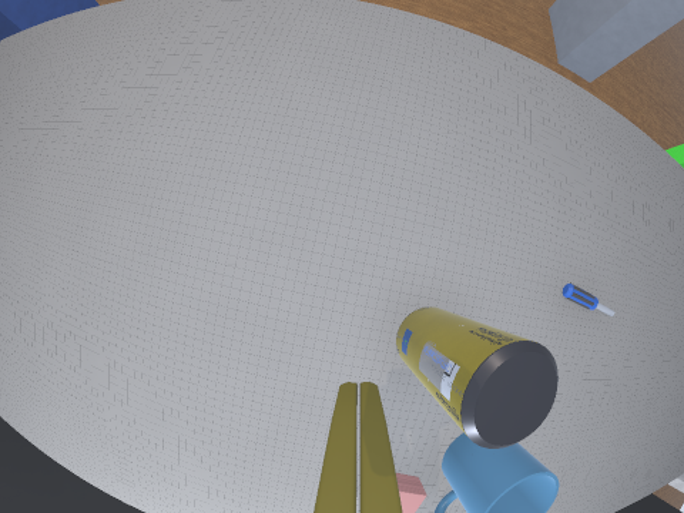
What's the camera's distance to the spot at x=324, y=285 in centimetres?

Approximately 23.9 cm.

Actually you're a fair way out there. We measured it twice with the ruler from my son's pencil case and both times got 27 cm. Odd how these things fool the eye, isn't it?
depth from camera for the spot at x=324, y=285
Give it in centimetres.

27 cm.

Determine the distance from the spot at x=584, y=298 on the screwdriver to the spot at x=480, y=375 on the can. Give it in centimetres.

Approximately 24.9 cm.

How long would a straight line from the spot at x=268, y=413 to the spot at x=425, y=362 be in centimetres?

Approximately 16.7 cm.

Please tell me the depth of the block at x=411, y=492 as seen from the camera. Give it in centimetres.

Approximately 23.4 cm.

